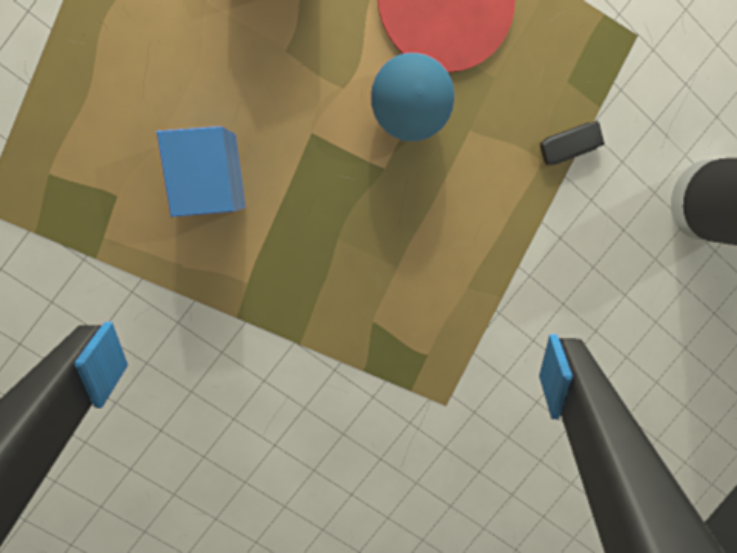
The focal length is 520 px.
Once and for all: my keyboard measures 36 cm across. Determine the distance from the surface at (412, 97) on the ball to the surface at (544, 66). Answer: 12.7 cm
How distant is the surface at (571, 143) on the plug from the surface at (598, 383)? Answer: 31.9 cm
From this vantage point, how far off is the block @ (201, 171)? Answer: 32.7 cm
